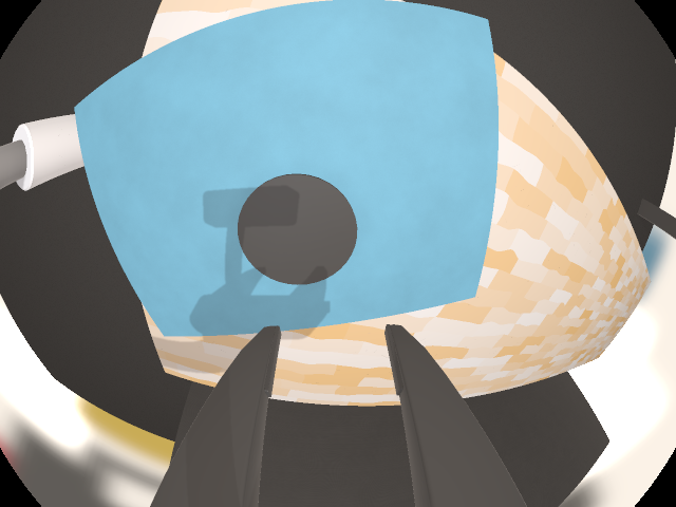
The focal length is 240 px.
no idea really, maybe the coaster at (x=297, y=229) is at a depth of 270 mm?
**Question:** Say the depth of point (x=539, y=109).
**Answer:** around 155 mm

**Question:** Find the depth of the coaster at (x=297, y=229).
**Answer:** around 198 mm

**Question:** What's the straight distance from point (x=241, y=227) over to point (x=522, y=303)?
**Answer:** around 384 mm

